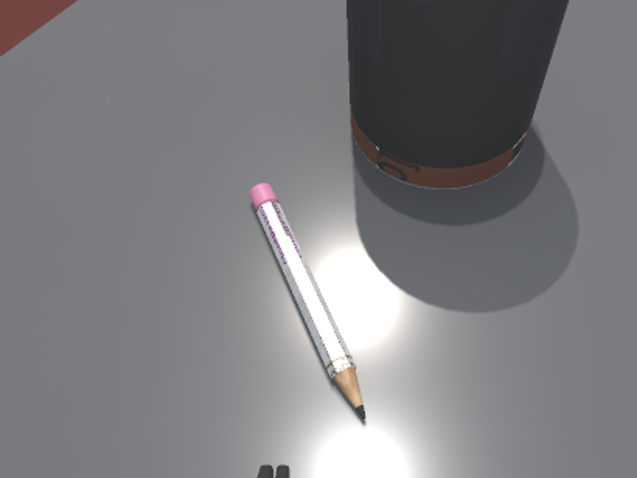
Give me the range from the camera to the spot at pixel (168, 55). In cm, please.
31.5
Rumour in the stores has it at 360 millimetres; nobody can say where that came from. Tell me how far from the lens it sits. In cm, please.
31.5
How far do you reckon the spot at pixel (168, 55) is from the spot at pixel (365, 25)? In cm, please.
13.7
